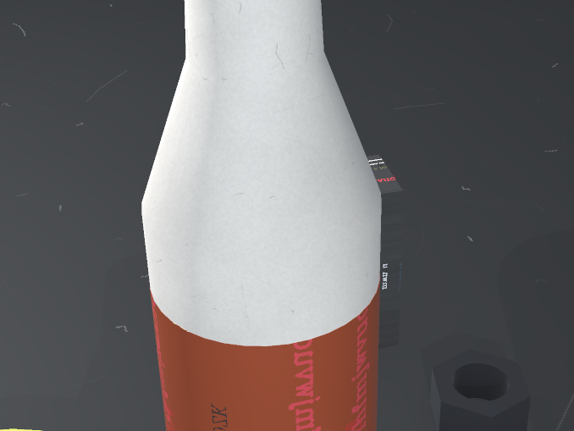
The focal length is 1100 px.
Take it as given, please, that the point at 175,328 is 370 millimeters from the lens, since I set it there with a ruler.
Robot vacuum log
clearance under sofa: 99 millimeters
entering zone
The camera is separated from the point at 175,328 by 370 millimeters.
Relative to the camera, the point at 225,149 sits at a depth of 334 millimeters.
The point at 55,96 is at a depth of 871 millimeters.
